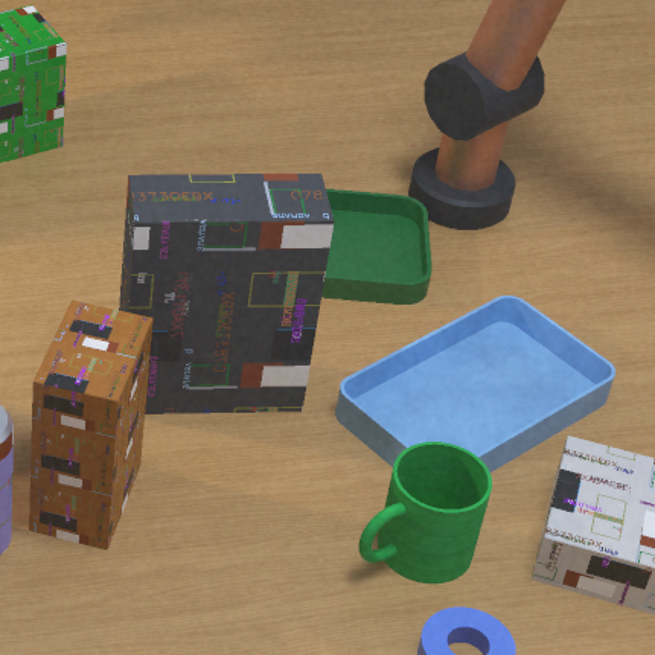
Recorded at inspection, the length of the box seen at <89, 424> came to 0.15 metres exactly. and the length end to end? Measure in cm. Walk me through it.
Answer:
True size = 15.0 cm, as given
There's nothing to calculate: the length is 15.0 cm.
